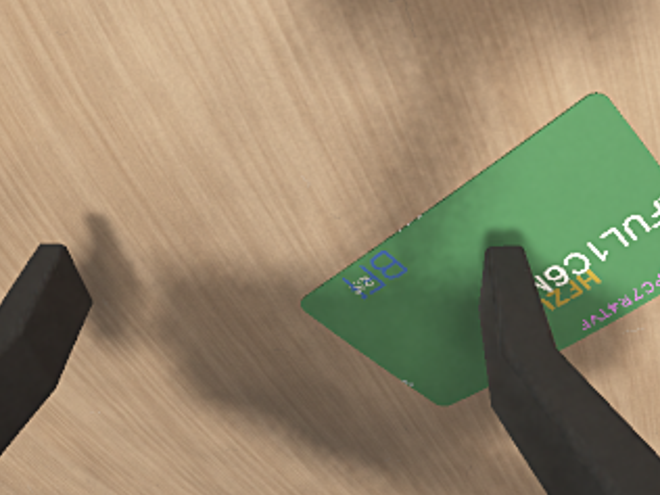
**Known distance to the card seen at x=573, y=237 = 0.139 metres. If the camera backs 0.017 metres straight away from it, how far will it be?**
0.156 metres

